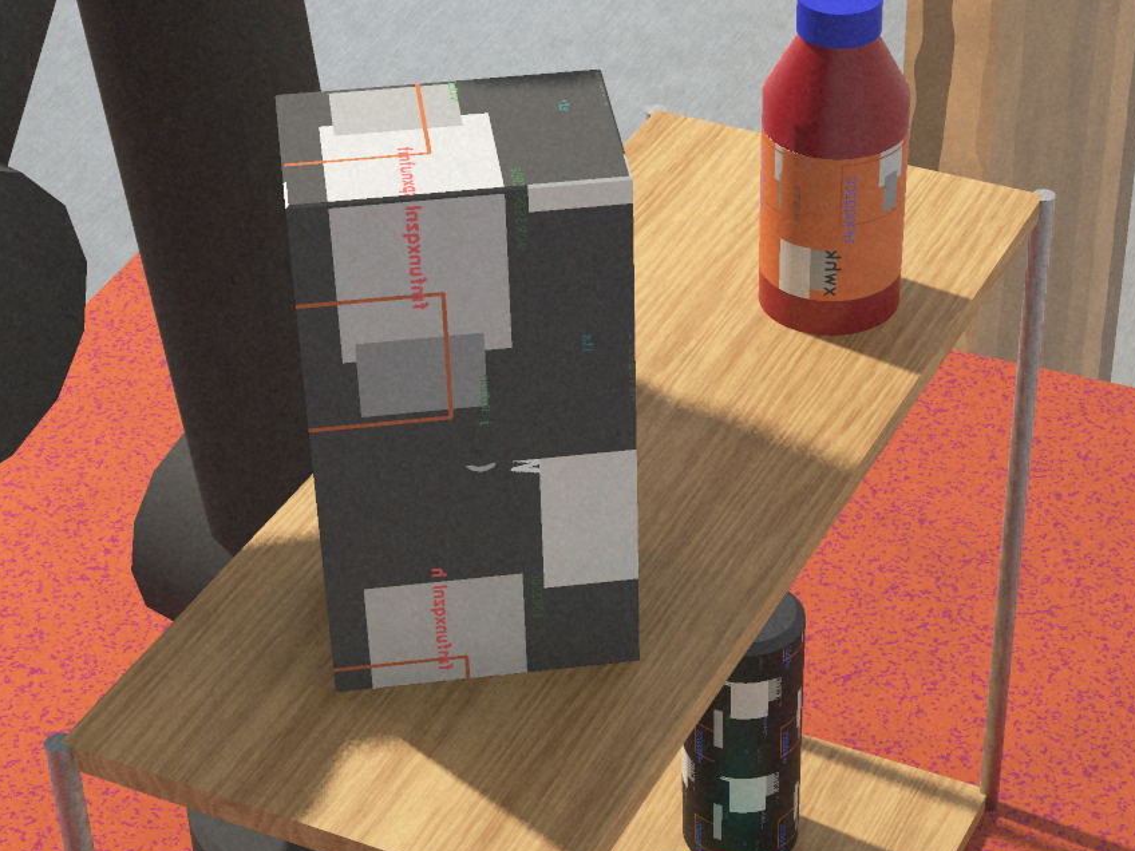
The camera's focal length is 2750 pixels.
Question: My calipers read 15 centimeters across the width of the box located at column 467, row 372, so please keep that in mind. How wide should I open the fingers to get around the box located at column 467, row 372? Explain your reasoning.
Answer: Physical size ≈ 15.0 cm (your figure)
There's nothing to calculate: the width is 15.0 cm.
